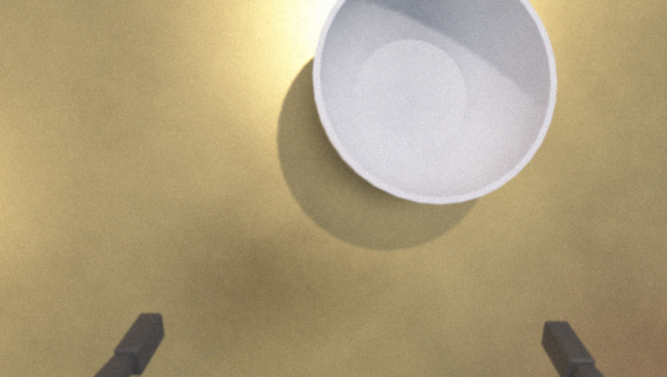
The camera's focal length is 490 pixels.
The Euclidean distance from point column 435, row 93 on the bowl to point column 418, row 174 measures 48 millimeters.
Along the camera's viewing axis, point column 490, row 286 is 271 millimeters out.
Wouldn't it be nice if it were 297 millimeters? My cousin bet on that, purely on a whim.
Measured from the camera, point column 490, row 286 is 271 millimeters away.
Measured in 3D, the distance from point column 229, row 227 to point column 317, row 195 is 48 millimeters.
